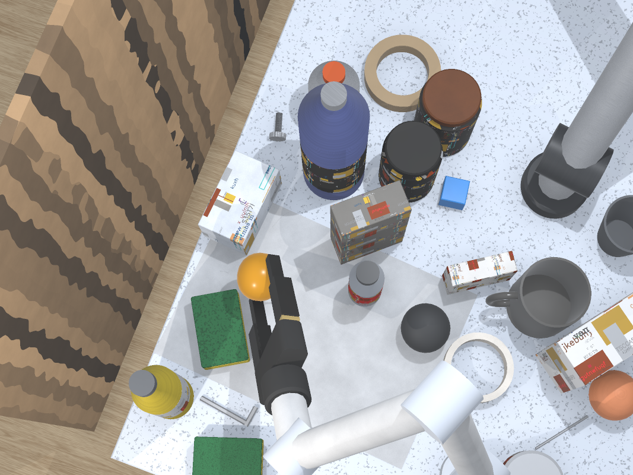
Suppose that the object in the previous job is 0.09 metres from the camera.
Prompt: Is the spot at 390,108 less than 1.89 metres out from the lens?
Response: yep

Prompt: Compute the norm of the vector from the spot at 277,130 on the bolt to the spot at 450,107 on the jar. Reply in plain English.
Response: Close to 0.26 metres.

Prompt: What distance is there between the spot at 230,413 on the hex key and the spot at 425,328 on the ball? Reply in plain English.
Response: It's about 0.29 metres.

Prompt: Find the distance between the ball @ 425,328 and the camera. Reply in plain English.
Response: Estimated at 1.38 metres.

